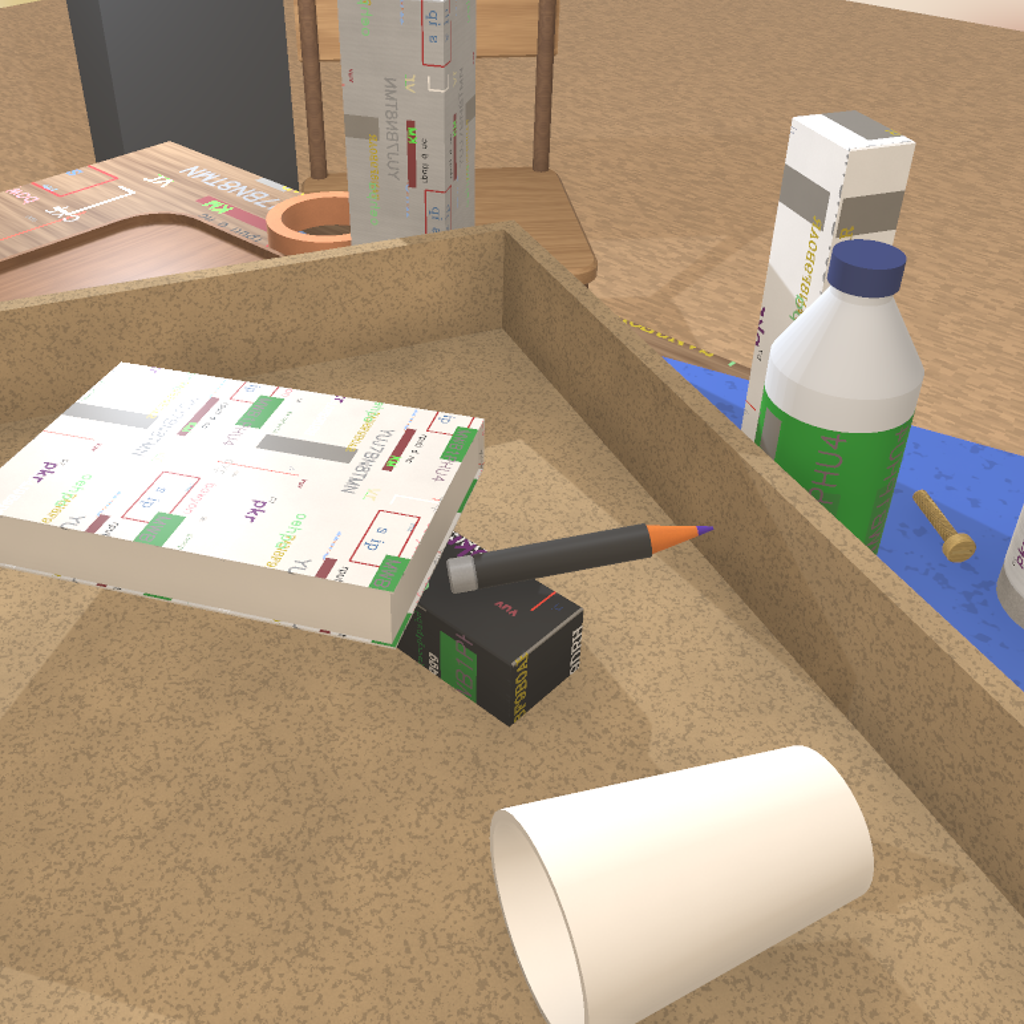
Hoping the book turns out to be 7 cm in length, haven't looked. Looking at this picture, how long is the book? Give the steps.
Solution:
Depth ≈ 51.6 cm
Edges: (20, 450), (449, 536)
Size in the image = sqrt((449 - 20)^2 + (536 - 450)^2) = 438 px
Focal length ≈ 1130 px
Physical size = depth * size in the image / focal length = 51.6 * 438 / 1130 = 20.0 cm
